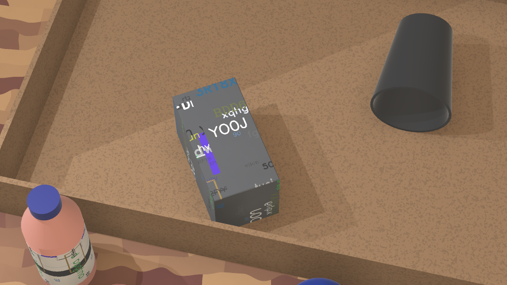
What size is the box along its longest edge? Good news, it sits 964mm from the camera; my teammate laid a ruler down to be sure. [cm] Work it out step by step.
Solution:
Distance from the camera ~ 96.4 cm (given)
Opposite edges: (201, 87), (253, 221)
Size in the image = sqrt((253 - 201)**2 + (221 - 87)**2) = 144 px
Focal length ~ 1080 px
True size = distance from the camera * size in the image / focal length = 96.4 * 144 / 1080 = 12.9 cm
